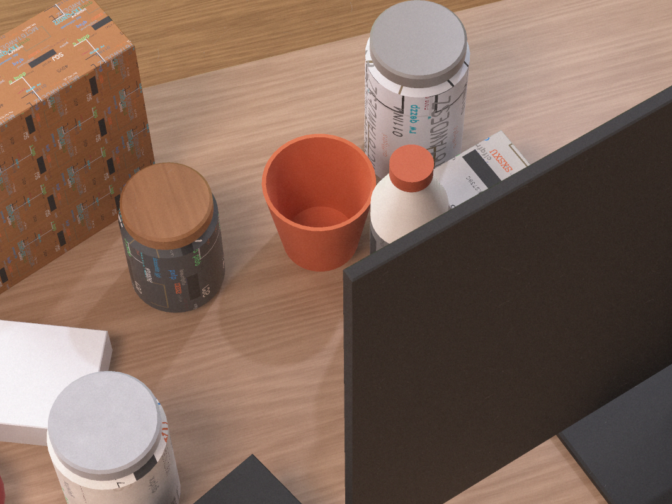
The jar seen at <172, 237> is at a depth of 1.28 m.
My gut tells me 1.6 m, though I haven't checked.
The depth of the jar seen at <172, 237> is 1.28 m.
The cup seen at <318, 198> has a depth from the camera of 1.41 m.
